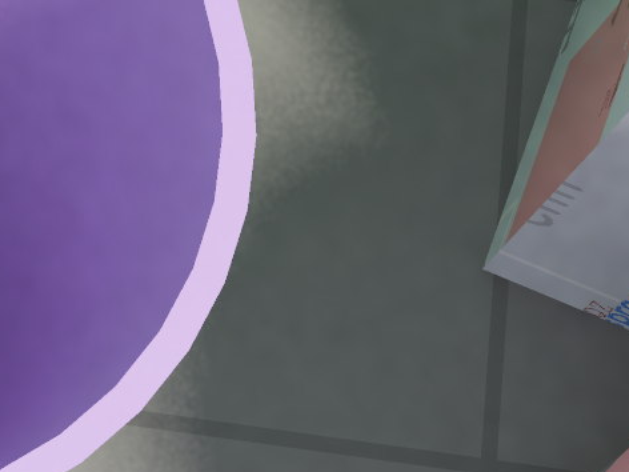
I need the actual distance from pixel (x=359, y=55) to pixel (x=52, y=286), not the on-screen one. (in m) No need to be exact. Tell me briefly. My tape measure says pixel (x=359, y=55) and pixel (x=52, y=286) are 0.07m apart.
It's 0.07m, as stated.
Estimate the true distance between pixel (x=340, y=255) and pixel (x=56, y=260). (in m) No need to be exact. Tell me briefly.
0.06m
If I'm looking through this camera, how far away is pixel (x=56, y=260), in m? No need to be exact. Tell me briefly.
It's 0.4m away.
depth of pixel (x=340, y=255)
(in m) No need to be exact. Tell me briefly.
It's 0.45m away.
